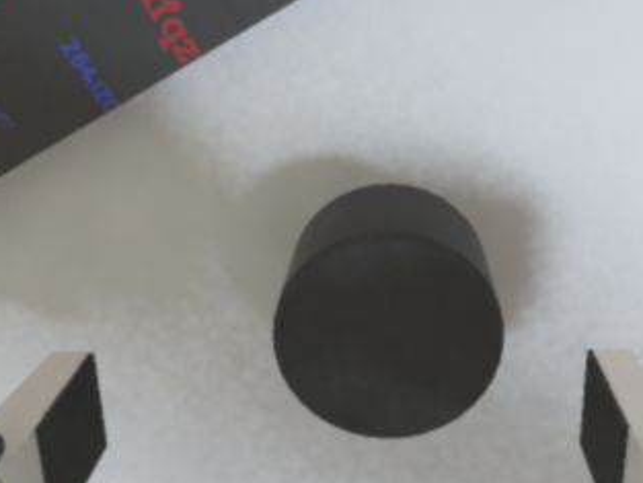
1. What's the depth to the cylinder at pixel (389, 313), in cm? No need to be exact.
15
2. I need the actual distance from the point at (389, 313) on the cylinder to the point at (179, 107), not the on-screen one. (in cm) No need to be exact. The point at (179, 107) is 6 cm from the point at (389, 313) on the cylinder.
6
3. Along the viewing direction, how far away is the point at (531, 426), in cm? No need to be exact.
18
